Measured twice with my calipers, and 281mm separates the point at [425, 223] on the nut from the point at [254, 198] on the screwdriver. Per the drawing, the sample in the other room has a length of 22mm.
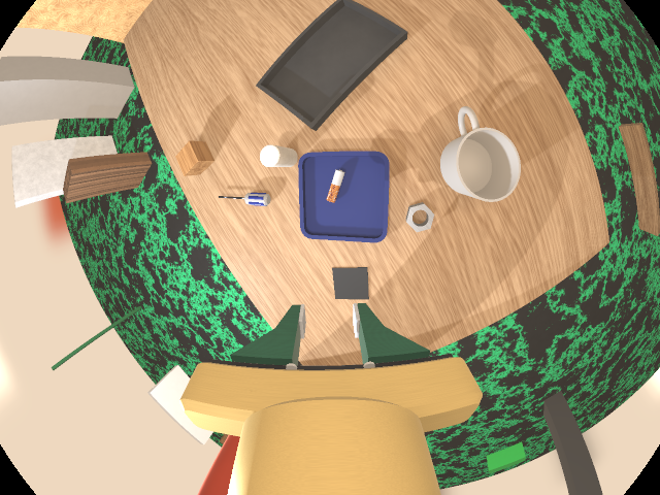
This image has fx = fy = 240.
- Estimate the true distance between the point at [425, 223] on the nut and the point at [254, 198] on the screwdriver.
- 281mm.
